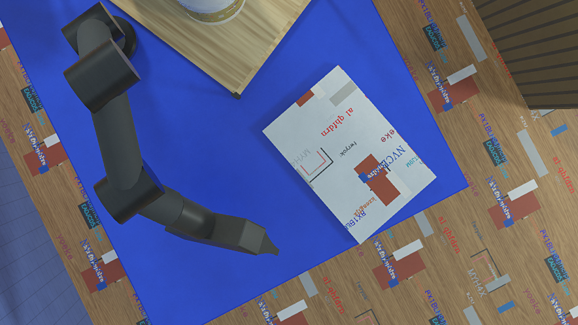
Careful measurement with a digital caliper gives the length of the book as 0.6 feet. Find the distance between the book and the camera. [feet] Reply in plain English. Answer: 4.1 feet.
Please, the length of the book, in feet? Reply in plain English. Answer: 0.6 feet.
